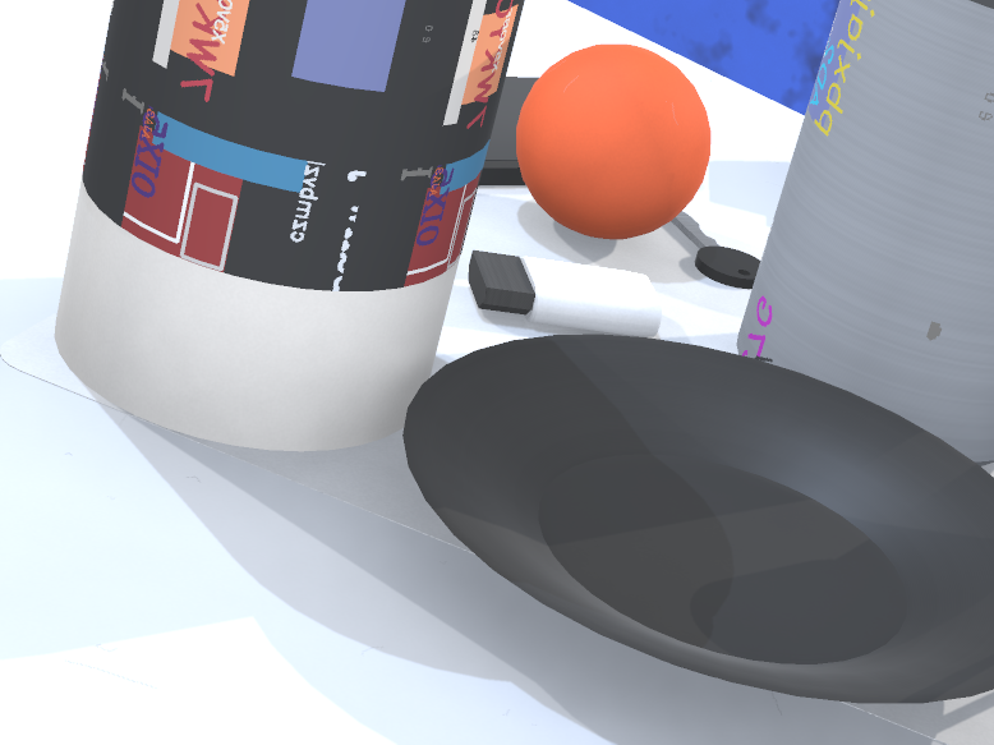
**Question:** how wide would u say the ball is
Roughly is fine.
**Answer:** Around 6 cm across.

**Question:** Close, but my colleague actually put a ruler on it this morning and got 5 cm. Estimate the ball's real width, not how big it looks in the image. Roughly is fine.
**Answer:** 5 cm wide.

